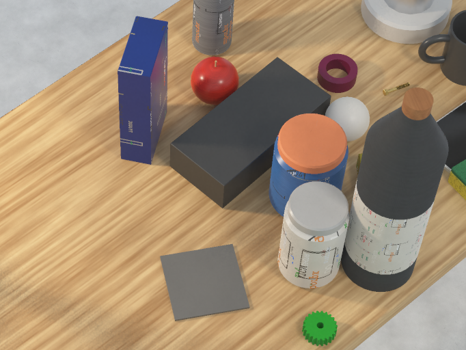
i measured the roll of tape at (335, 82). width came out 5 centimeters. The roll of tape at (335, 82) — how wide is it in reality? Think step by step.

True size ≈ 5.0 cm (from the question)
So the width is 5.0 cm.
